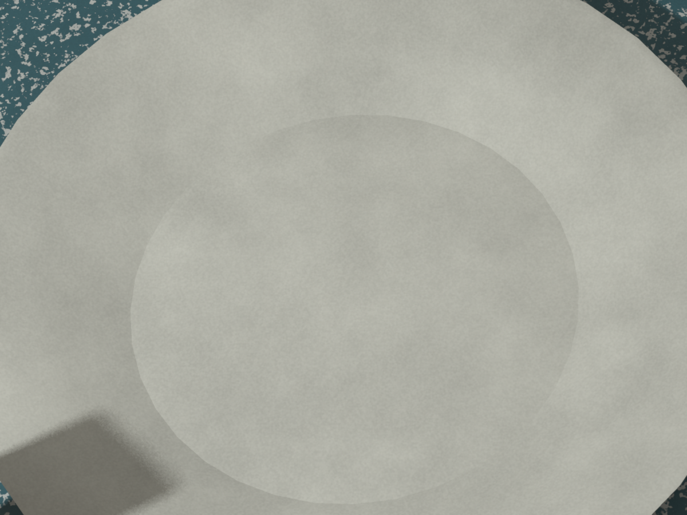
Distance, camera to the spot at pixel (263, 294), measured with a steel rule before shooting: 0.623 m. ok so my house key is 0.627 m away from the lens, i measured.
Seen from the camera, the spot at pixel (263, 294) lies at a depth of 0.623 m.
